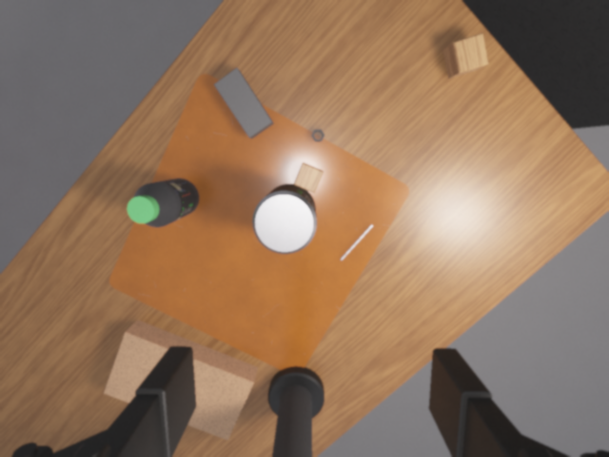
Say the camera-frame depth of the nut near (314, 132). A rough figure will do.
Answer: 47cm
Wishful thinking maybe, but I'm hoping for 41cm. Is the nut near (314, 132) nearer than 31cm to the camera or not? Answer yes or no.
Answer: no
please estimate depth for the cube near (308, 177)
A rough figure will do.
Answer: 46cm
